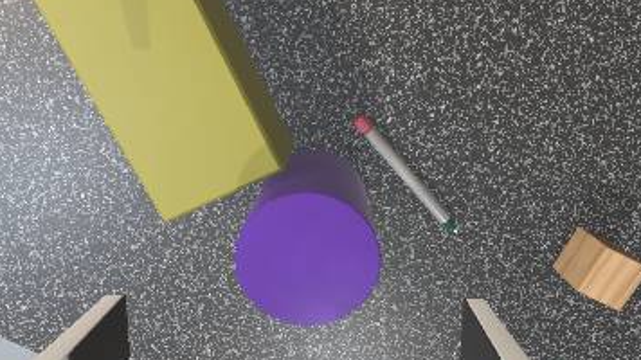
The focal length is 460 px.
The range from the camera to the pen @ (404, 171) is 251 mm.
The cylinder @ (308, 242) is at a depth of 188 mm.
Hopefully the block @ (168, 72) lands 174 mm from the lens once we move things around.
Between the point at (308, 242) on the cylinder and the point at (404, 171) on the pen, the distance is 86 mm.
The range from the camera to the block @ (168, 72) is 188 mm.
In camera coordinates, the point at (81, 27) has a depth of 184 mm.
